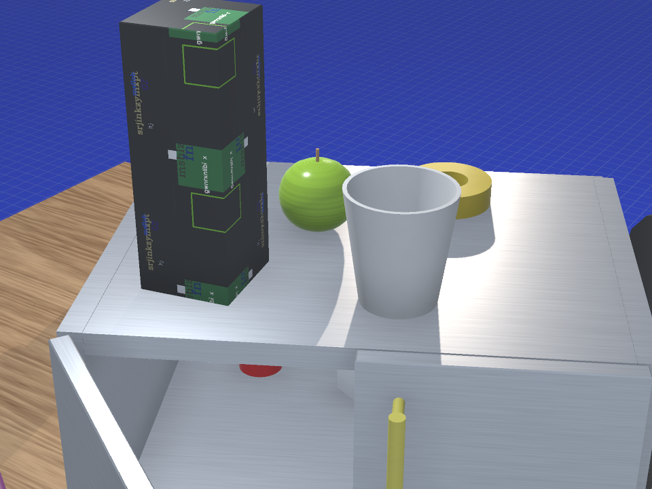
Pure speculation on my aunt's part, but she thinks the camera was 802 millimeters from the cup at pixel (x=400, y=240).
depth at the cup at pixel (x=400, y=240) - 747 millimeters
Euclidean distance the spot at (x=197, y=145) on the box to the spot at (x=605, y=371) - 296 millimeters
